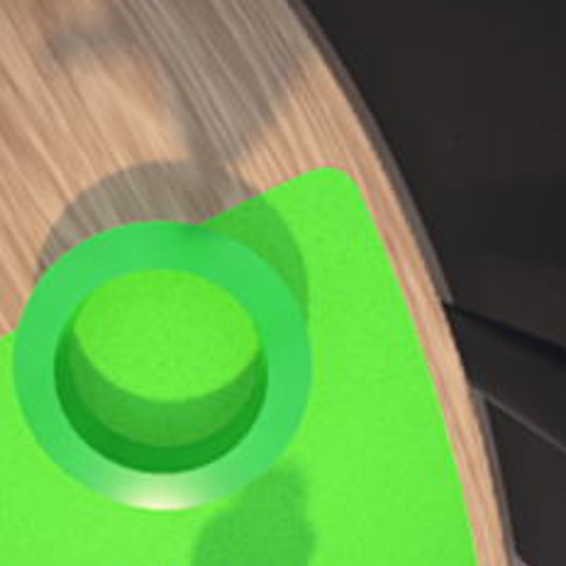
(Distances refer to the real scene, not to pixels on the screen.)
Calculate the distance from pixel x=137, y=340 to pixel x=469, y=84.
~58.4 centimetres.

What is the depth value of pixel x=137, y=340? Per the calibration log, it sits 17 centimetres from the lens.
17 centimetres.

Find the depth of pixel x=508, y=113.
~52 centimetres.

